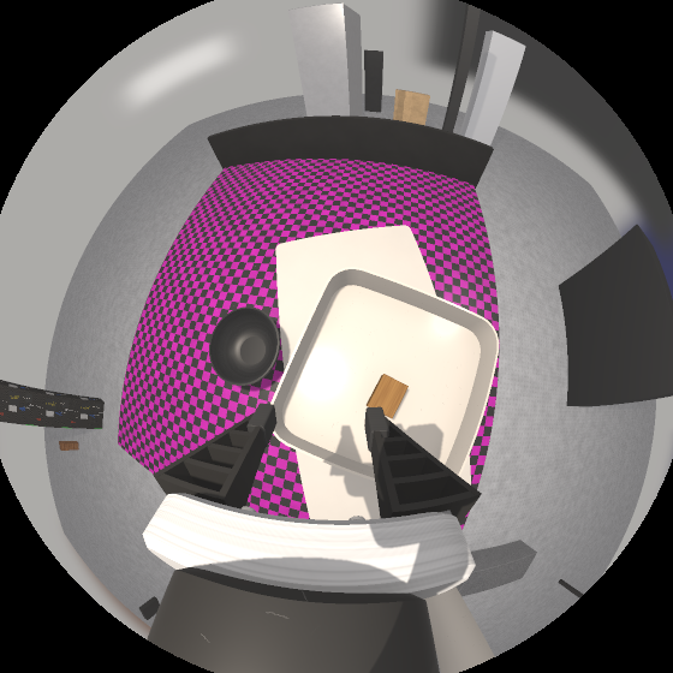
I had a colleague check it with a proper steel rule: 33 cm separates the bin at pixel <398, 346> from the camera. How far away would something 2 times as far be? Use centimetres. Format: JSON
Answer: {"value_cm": 66}
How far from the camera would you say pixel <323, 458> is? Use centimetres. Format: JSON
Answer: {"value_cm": 25.2}
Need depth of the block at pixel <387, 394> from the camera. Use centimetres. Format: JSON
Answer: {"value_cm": 28.2}
